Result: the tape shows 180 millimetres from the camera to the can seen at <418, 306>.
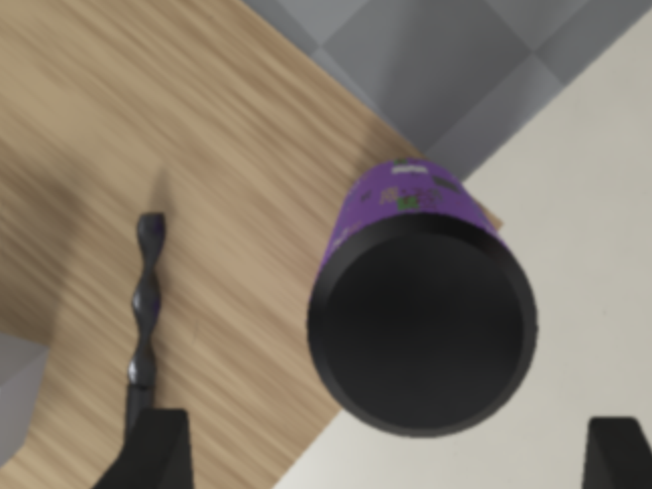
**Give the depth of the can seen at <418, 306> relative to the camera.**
180 millimetres, going by the figure you gave.

